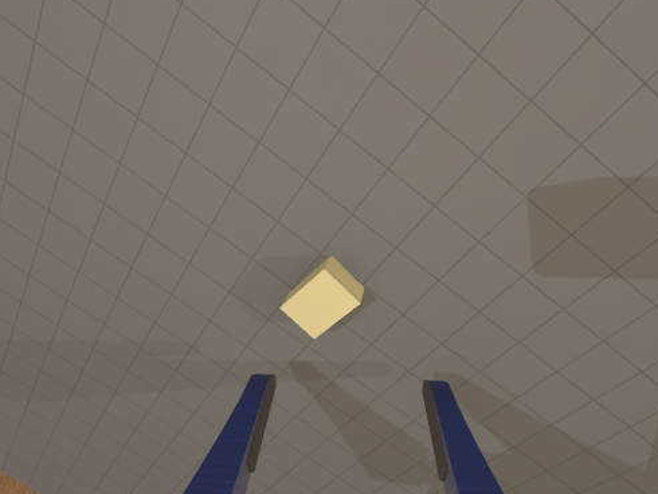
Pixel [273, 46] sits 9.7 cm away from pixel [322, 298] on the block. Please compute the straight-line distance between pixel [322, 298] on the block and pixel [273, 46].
Straight line: 9.7 cm.
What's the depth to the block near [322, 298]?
It's 15.3 cm away.
